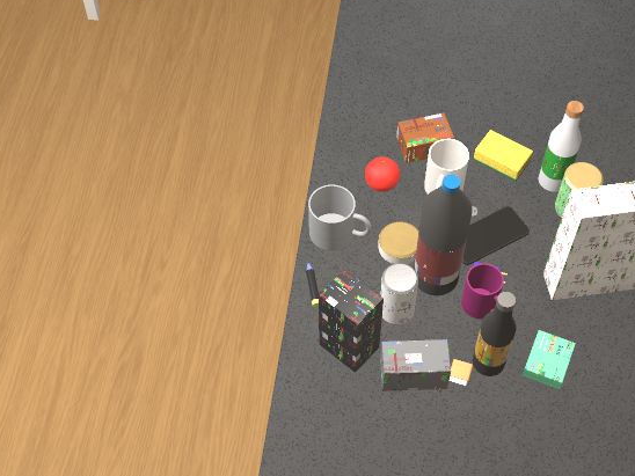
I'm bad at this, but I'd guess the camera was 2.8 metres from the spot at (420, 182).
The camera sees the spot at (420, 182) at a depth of 2.2 metres.
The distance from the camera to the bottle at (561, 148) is 2 metres.
